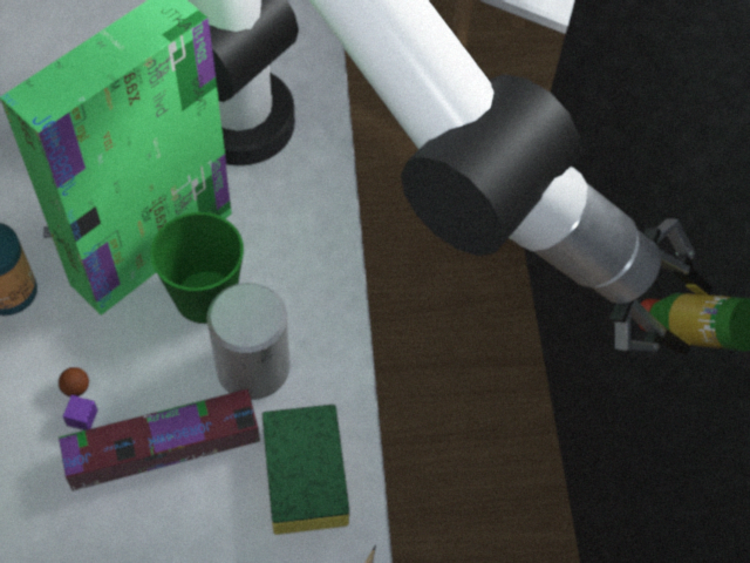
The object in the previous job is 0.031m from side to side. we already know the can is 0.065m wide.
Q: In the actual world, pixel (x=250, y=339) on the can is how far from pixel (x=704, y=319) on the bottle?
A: 0.371m
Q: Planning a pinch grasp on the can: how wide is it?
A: 0.065m
